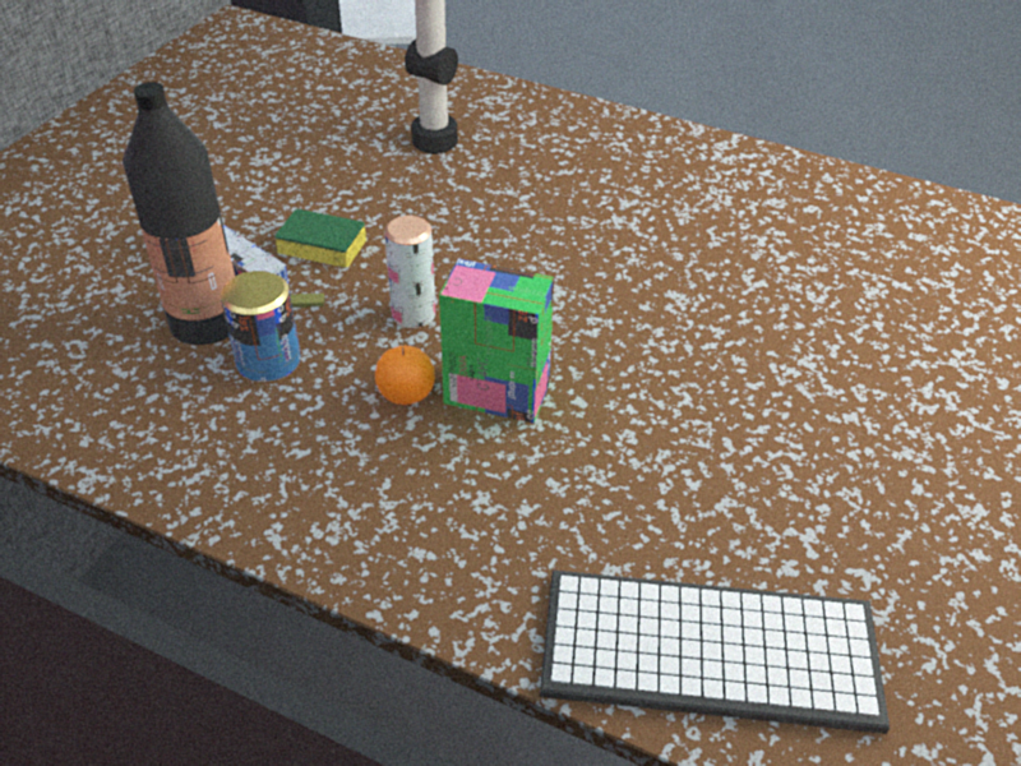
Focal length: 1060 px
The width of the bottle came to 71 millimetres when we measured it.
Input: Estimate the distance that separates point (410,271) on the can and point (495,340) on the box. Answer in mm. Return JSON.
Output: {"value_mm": 145}
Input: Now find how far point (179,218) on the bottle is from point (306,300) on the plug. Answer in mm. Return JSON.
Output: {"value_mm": 179}
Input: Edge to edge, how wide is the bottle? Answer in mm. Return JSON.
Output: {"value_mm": 71}
